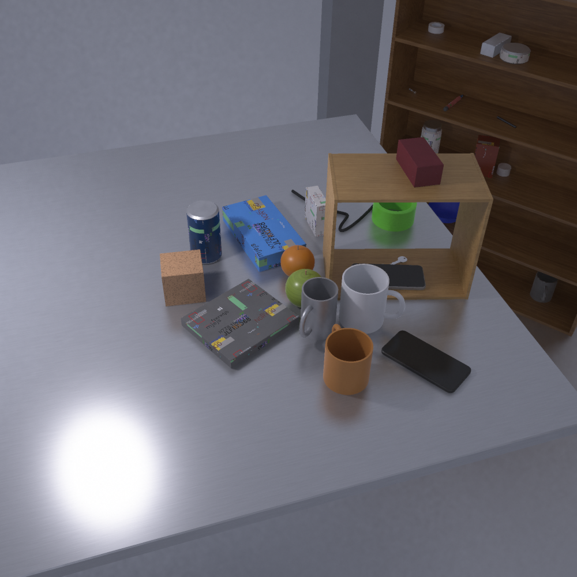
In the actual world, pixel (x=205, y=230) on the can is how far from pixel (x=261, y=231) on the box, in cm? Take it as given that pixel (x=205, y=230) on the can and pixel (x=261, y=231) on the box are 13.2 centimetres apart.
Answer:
The stated value is 13.2 centimeters.
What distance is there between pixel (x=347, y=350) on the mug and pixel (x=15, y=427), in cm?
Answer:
Straight line: 54.6 centimeters.
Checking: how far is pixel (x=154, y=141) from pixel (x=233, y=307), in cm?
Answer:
217 centimeters
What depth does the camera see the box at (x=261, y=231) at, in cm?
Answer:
139.8 centimeters.
